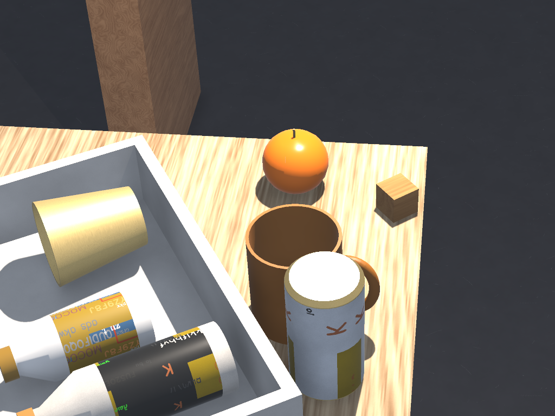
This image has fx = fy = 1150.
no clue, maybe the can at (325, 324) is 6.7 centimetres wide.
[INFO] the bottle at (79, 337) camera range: 99.2 centimetres
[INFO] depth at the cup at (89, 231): 107.1 centimetres
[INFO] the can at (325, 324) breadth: 6.4 centimetres
